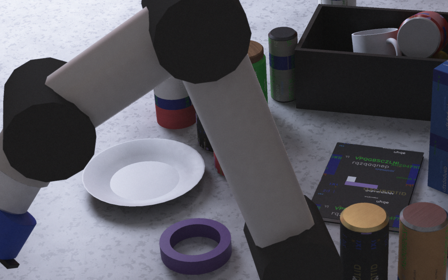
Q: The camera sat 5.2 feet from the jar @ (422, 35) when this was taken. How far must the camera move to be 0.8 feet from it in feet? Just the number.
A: 4.4
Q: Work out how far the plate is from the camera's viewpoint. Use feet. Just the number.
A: 5
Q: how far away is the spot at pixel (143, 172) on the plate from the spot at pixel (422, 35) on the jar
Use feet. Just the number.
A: 1.6
